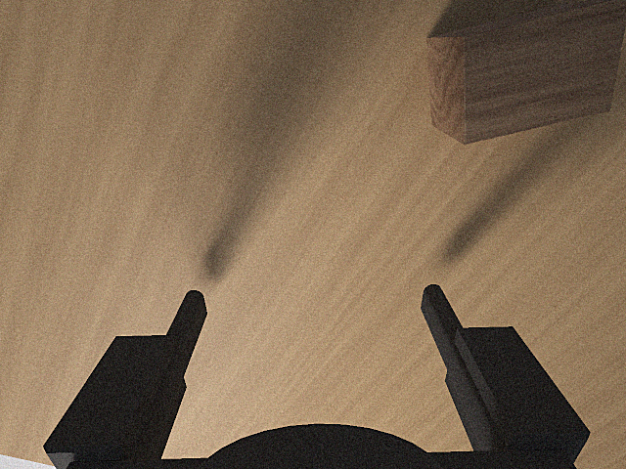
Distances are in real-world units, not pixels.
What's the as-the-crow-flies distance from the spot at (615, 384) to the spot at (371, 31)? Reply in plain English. The distance is about 216 mm.
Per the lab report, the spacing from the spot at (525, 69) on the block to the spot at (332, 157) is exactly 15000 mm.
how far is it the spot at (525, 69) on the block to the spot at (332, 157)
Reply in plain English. That 15000 mm doesn't fit this picture. I'd estimate 58 mm.
